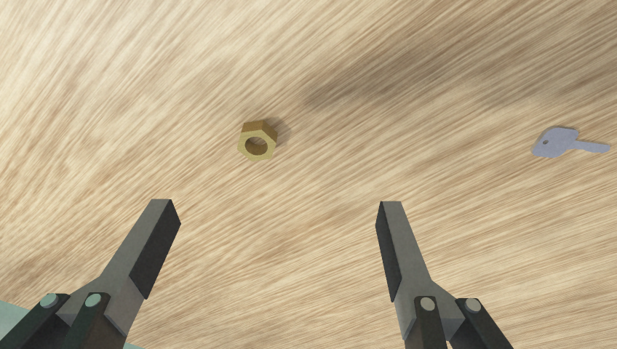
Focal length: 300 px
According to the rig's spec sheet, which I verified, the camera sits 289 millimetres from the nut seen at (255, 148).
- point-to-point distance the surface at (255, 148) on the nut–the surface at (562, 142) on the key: 301 millimetres
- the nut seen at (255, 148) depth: 289 millimetres
